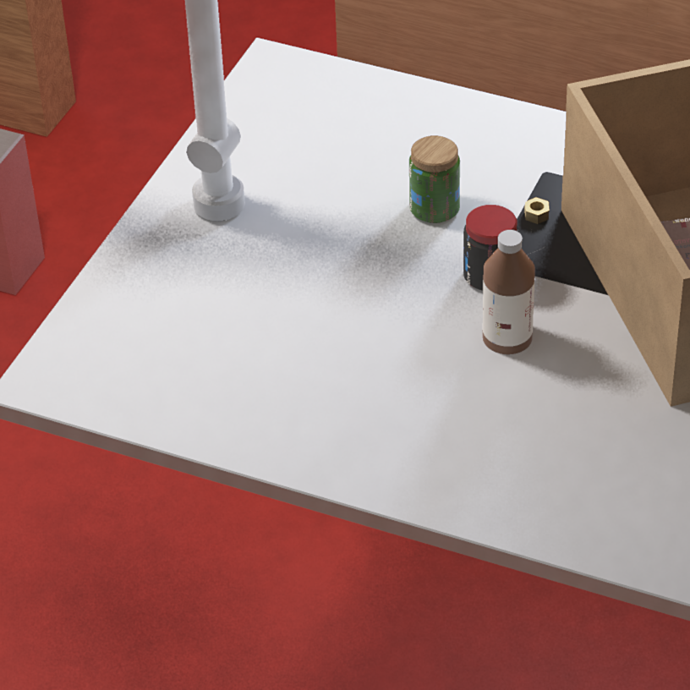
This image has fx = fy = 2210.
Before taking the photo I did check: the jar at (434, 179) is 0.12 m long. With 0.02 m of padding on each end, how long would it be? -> That would be 0.16 m.
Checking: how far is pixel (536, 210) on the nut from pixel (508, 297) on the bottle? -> A string stretched from pixel (536, 210) on the nut to pixel (508, 297) on the bottle would measure 0.28 m.
